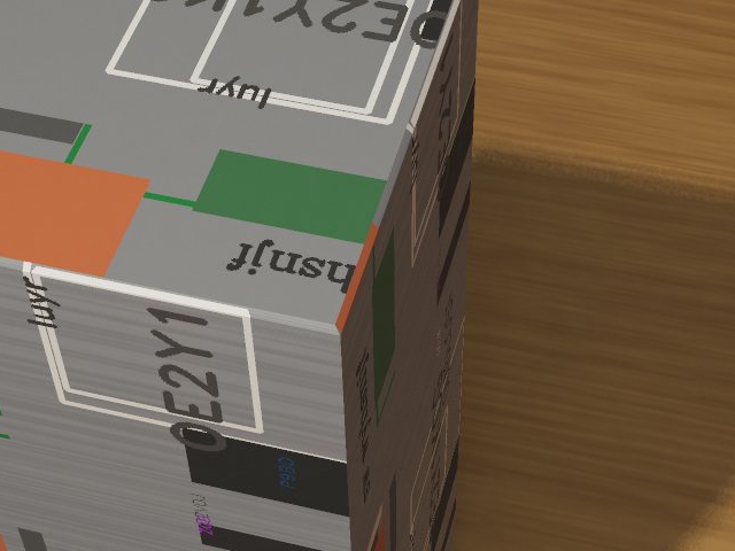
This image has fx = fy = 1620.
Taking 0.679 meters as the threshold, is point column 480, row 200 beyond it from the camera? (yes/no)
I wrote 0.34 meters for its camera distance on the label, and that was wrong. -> No
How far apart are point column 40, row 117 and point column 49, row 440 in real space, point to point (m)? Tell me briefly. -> Approximately 0.043 meters.
